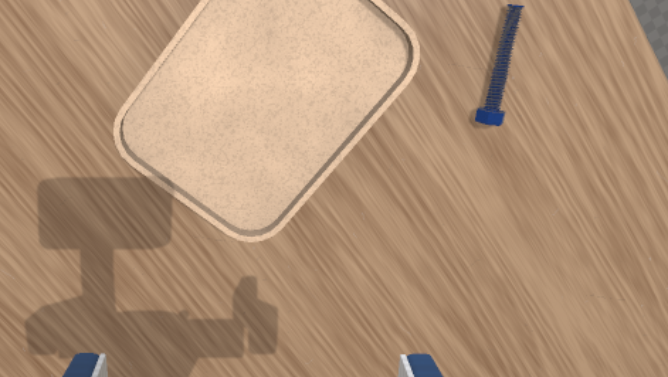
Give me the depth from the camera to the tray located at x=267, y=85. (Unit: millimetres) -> 298 mm
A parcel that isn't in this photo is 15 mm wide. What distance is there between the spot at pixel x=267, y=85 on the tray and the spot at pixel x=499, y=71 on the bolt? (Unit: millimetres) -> 111 mm
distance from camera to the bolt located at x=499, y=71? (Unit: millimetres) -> 307 mm
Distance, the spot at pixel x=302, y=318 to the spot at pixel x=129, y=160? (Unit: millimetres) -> 130 mm
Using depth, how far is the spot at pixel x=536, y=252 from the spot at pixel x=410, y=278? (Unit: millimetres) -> 69 mm
